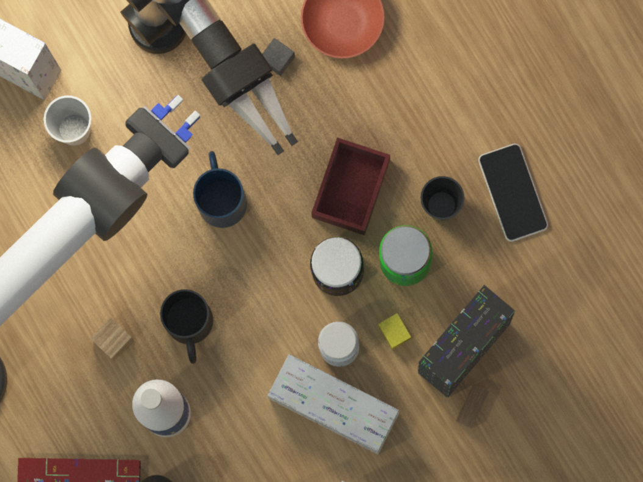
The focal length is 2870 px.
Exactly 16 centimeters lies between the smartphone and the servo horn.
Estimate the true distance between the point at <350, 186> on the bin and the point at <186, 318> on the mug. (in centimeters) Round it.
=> 34
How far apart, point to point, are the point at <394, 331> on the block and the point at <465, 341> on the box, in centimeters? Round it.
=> 20
